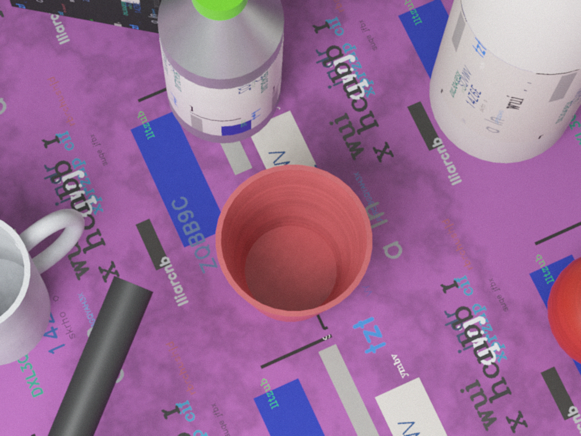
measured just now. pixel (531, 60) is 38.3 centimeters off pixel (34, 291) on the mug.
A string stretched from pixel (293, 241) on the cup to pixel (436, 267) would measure 11.2 centimeters.
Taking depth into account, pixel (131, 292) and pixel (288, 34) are 31.7 centimeters apart.
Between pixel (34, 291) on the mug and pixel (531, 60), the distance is 38.3 centimeters.
